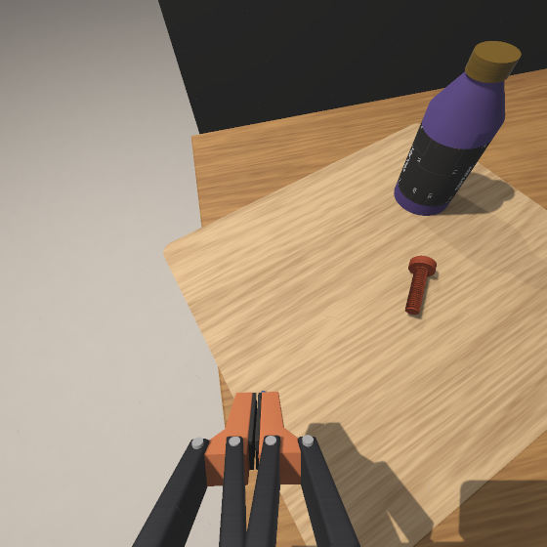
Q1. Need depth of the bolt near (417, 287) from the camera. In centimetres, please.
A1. approximately 25.9 cm

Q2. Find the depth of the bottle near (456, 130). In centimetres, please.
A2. approximately 23.3 cm

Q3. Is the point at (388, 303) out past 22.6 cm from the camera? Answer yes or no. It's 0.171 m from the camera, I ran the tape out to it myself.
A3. no

